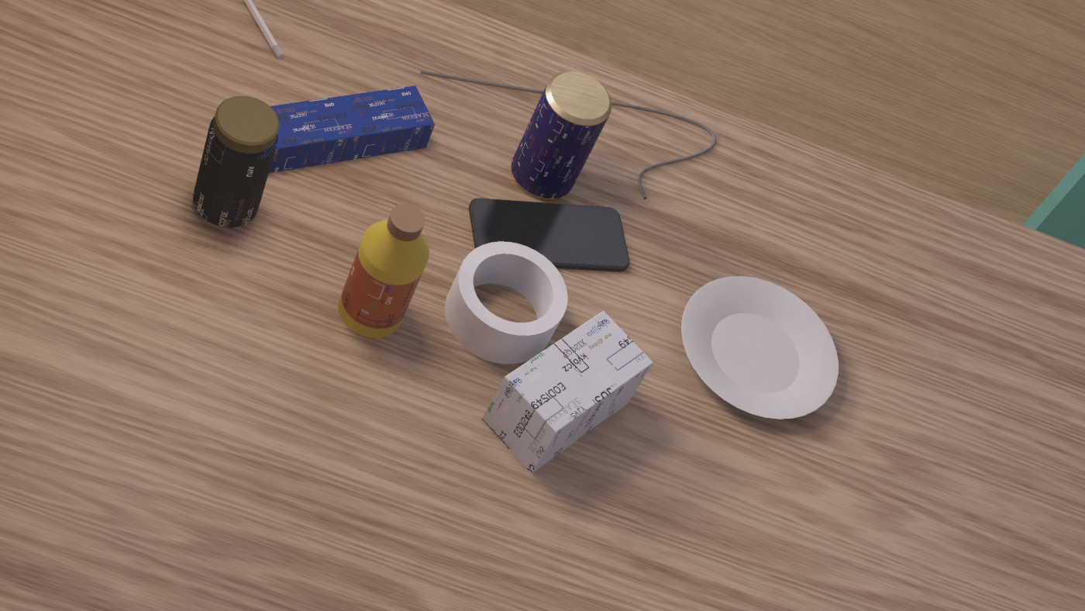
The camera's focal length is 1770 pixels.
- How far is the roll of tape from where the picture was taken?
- 1.65 m
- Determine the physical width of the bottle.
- 0.06 m
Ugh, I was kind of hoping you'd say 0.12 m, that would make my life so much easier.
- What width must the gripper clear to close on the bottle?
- 0.06 m
